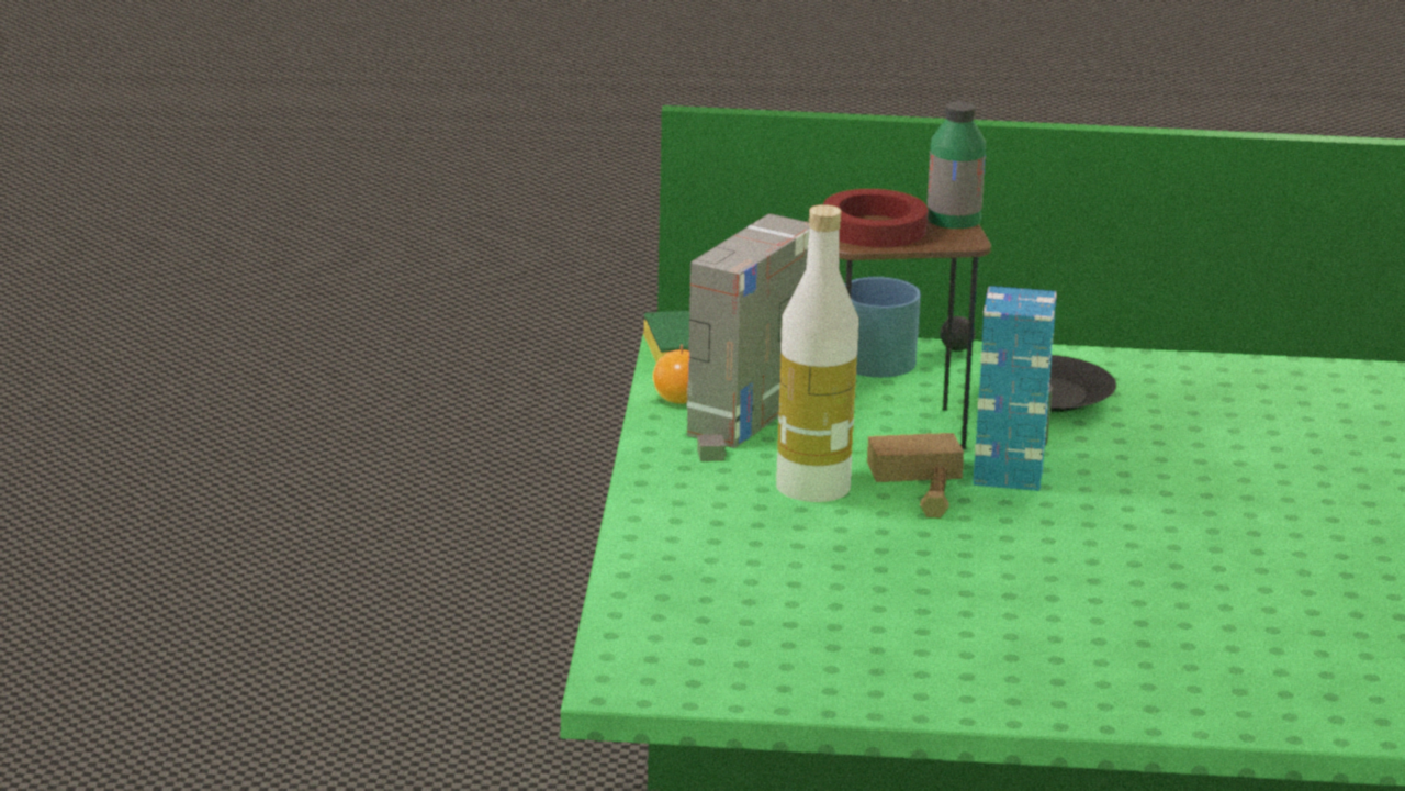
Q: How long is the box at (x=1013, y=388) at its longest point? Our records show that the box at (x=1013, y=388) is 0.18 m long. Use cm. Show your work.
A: Physical size = 18.0 cm (as stated)
So the length is 18.0 cm.
